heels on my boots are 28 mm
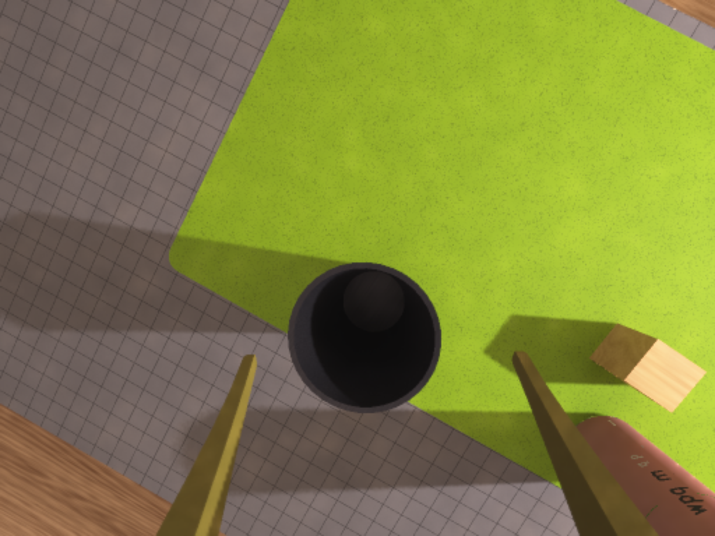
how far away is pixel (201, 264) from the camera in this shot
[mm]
306
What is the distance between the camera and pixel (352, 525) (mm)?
314
